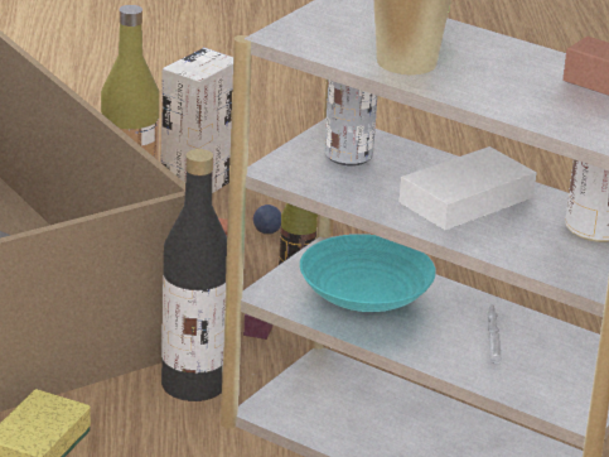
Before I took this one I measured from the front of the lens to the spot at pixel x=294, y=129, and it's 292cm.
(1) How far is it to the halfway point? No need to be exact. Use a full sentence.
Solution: It works out to 146cm.
